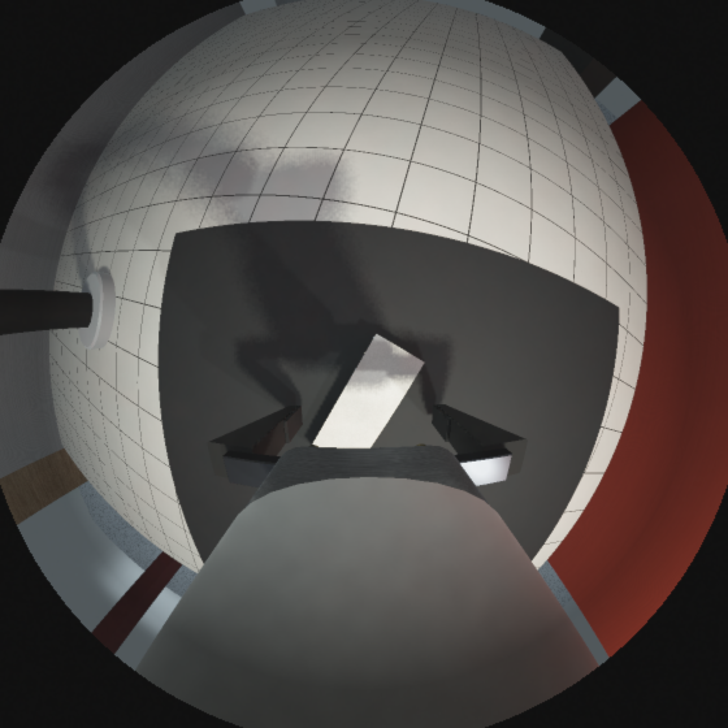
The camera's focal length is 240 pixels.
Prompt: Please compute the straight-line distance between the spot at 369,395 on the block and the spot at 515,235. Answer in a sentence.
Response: Measured in 3D, the distance from the spot at 369,395 on the block to the spot at 515,235 is 0.154 meters.

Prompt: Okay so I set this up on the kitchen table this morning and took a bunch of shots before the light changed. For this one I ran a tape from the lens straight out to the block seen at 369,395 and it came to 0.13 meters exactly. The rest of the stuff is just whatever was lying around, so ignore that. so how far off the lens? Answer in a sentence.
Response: The camera is separated from the block seen at 369,395 by 0.13 meters.

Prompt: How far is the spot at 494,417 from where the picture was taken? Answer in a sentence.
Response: In camera coordinates, the spot at 494,417 has a depth of 0.145 meters.

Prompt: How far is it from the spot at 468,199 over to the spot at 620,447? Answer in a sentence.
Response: Taking depth into account, the spot at 468,199 and the spot at 620,447 are 0.581 meters apart.

